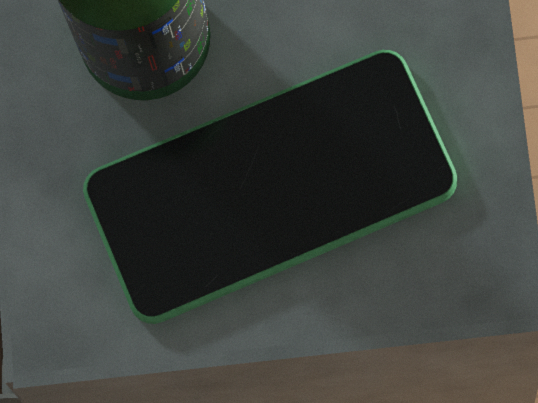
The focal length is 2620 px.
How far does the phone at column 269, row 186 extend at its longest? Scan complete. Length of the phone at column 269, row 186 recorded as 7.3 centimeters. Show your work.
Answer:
Real size = 7.3 cm (from the question)
There's nothing to calculate: the length is 7.3 cm.
